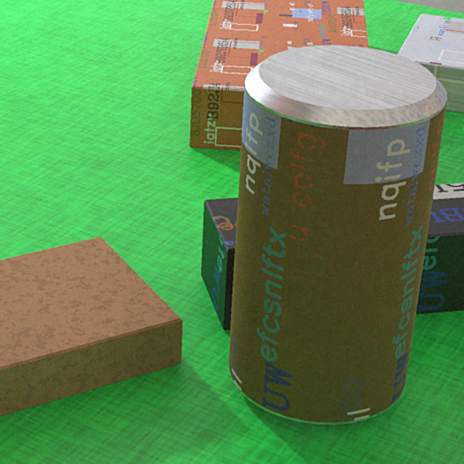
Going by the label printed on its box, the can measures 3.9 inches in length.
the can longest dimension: 3.9 inches.
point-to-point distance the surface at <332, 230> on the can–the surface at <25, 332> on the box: 3.6 inches.
